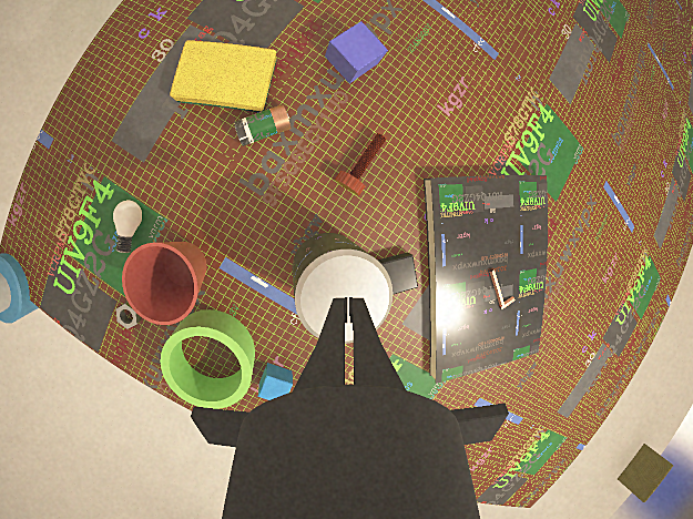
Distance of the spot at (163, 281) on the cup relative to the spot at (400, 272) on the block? Close to 24.5 cm.
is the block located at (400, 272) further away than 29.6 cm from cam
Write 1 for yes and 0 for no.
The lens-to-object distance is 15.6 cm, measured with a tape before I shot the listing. 0
